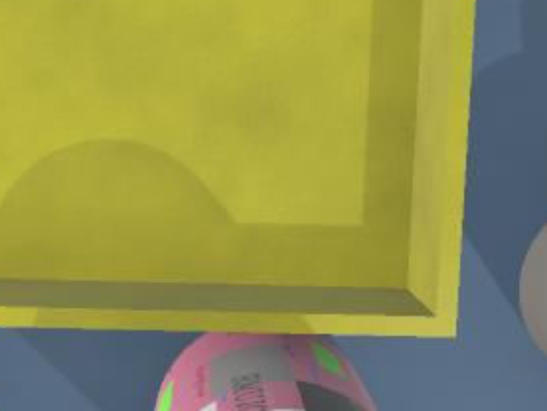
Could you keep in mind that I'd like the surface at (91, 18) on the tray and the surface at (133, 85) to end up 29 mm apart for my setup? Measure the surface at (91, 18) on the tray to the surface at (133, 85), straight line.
roughly 26 mm
